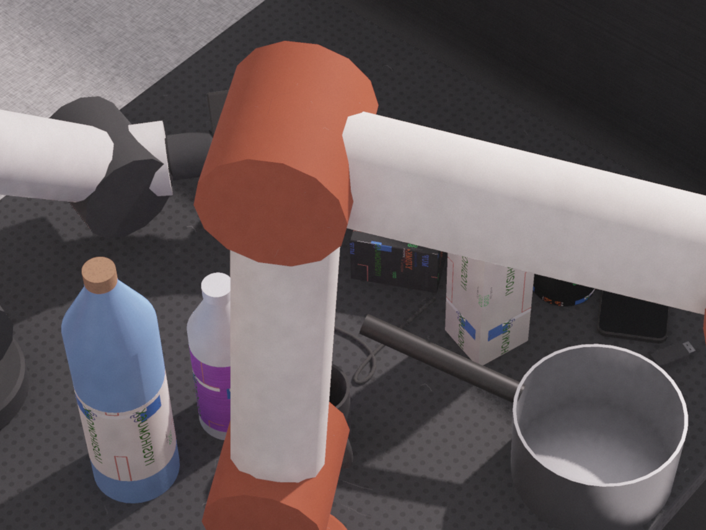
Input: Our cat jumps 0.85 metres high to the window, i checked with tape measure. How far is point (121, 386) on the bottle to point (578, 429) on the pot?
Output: 0.49 metres
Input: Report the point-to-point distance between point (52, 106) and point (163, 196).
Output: 1.28 metres
